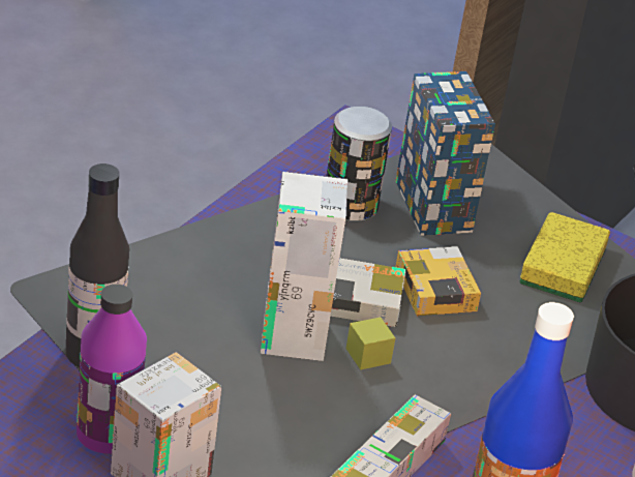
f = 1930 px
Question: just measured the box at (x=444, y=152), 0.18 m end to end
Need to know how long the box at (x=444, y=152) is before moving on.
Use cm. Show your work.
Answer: True span ≈ 18.0 cm, as given
No estimate is needed, so the answer is 18.0 cm.
